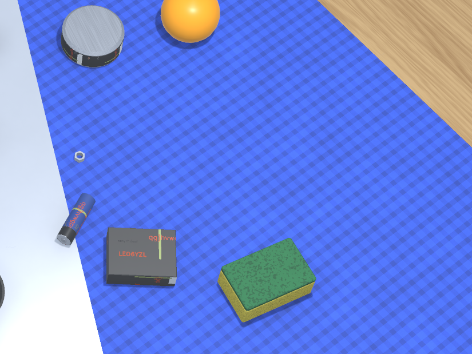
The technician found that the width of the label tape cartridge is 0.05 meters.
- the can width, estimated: 0.08 meters
